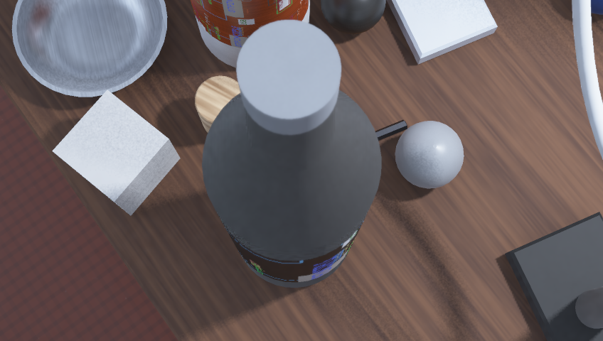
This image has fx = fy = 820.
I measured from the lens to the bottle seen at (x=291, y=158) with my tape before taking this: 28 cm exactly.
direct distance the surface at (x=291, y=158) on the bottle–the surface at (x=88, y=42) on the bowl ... 33 cm
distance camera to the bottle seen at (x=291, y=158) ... 28 cm
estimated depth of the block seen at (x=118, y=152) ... 50 cm
